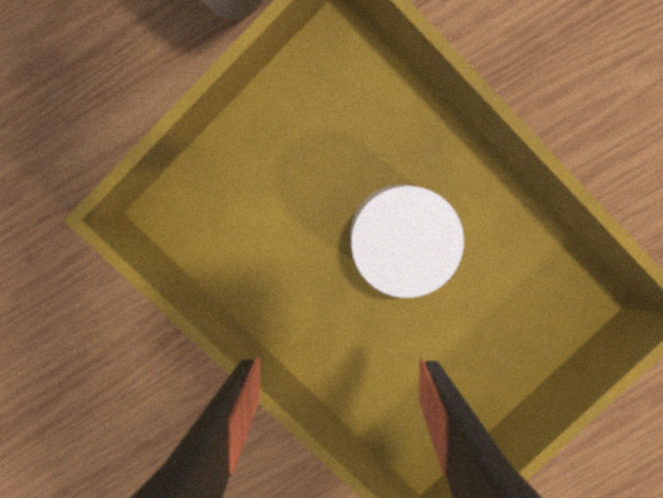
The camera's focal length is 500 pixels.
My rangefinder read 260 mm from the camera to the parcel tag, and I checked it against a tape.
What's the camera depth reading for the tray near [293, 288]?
Maybe 251 mm.
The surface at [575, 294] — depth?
Depth: 248 mm.
